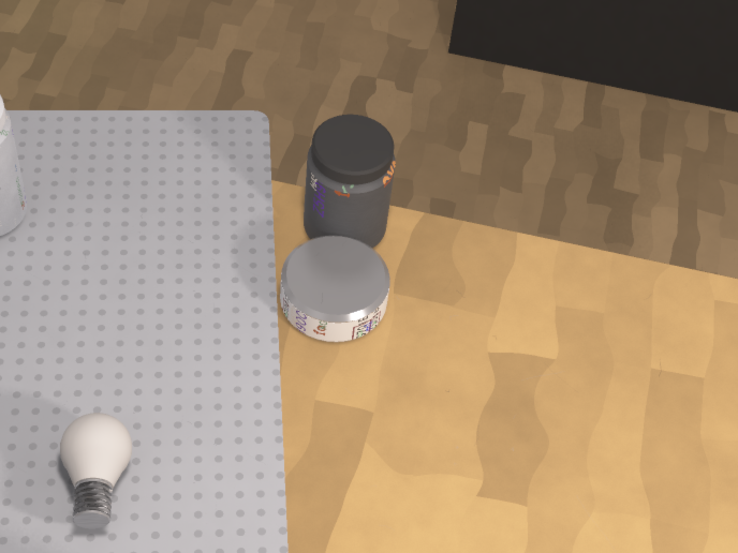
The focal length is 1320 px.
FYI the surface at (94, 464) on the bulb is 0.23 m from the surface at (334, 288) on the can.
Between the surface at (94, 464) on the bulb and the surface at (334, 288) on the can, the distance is 0.23 m.
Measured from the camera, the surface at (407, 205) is 1.95 m away.
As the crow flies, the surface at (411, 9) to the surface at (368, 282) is 1.28 m.
